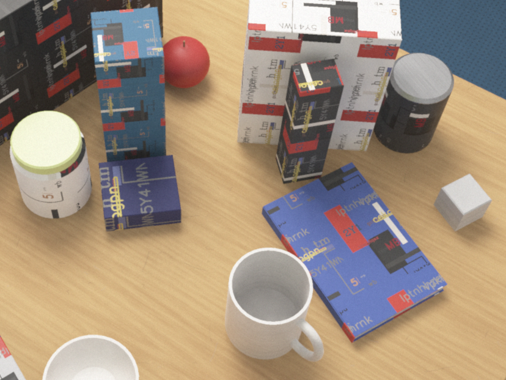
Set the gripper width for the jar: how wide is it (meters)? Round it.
0.08 m
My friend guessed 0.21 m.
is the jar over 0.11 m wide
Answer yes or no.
No
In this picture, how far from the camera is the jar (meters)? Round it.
0.96 m
